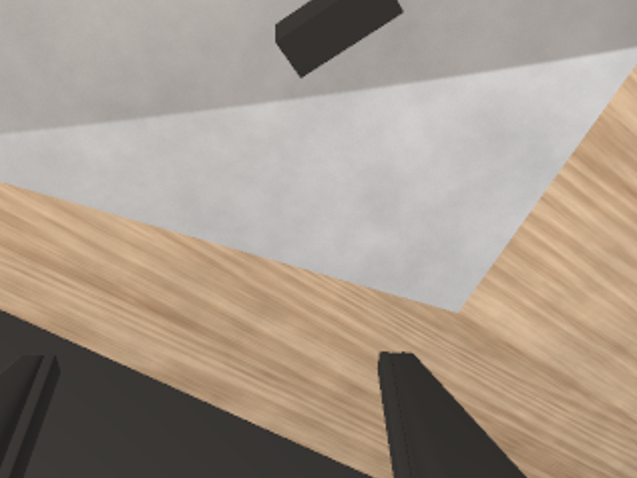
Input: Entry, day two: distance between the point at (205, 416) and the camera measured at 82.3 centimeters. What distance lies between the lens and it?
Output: 82.3 centimeters
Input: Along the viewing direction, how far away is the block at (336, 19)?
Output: about 34.9 centimeters
